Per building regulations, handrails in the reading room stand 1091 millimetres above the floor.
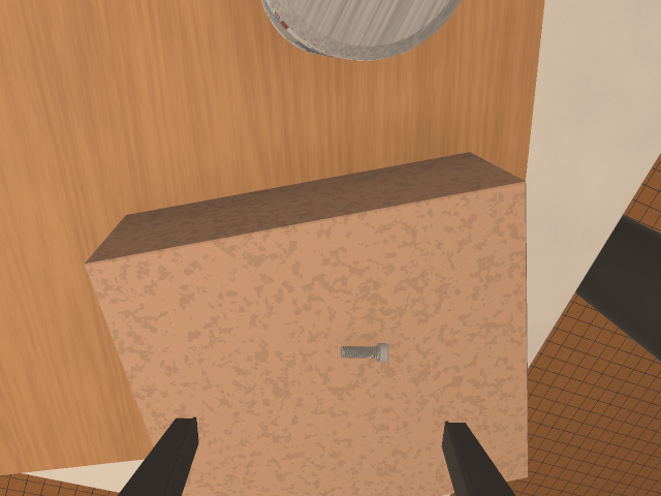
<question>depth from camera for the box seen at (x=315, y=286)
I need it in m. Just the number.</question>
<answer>0.234</answer>
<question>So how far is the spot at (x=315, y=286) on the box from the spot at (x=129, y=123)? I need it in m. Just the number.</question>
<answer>0.133</answer>
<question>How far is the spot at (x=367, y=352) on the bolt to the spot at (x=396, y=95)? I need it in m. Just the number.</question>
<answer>0.138</answer>
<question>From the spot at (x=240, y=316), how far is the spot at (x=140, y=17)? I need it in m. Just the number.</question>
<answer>0.154</answer>
